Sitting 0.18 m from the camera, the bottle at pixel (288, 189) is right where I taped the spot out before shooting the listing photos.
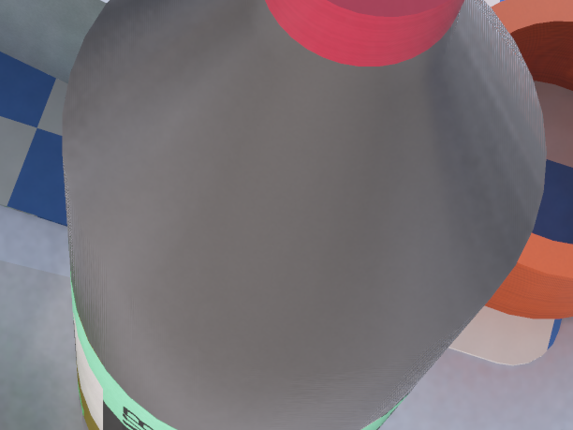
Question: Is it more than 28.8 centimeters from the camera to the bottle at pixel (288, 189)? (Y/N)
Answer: N

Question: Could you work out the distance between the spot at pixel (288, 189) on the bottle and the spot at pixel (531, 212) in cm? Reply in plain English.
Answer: As the crow flies, the spot at pixel (288, 189) on the bottle to the spot at pixel (531, 212) is 4.4 centimeters.

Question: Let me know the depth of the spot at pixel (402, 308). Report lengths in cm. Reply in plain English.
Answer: The distance from the camera to the spot at pixel (402, 308) is 19.6 centimeters.

